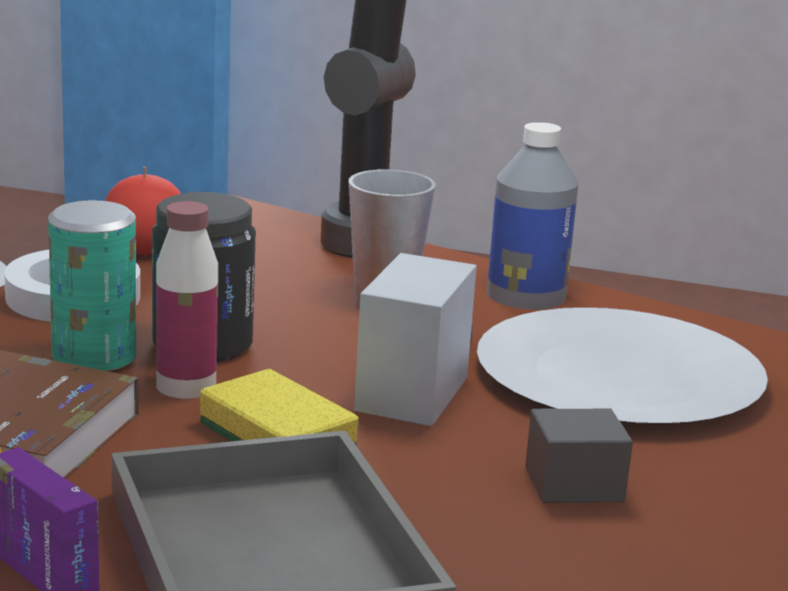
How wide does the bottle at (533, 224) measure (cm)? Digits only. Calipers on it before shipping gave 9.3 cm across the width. 9.3
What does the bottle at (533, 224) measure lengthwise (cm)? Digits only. 21.8
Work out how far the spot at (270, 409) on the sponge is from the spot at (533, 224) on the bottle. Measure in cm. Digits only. 48.7
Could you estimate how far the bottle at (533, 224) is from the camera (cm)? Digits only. 187
